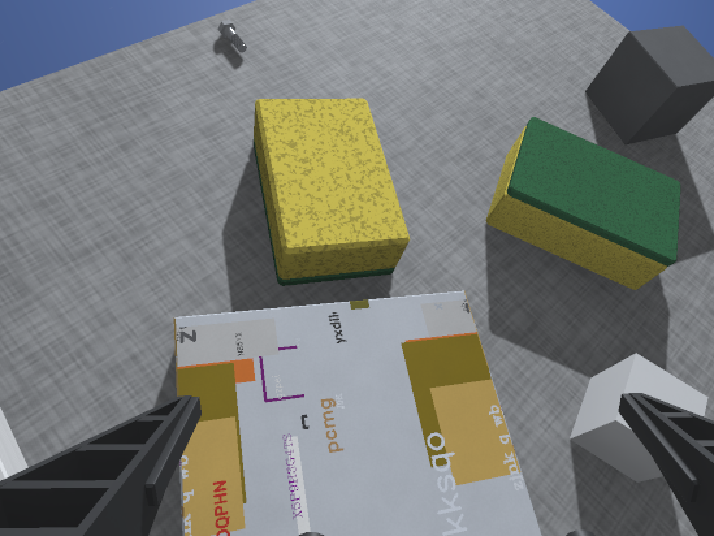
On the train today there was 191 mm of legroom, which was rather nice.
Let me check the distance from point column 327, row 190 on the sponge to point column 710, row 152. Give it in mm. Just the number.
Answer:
303
